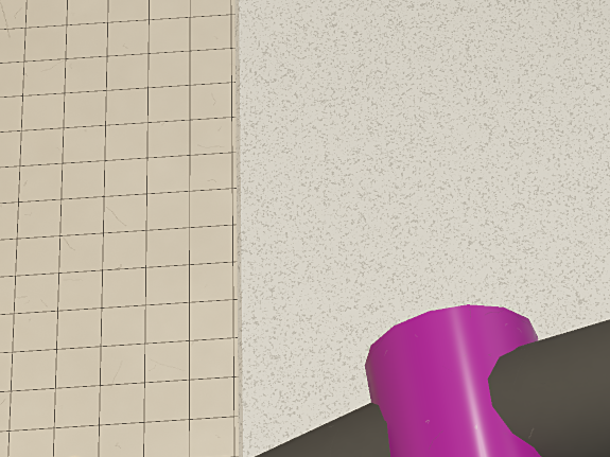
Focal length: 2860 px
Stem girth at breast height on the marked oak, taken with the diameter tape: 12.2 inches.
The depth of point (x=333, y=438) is 34.4 inches.
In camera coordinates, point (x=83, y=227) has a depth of 79.6 inches.
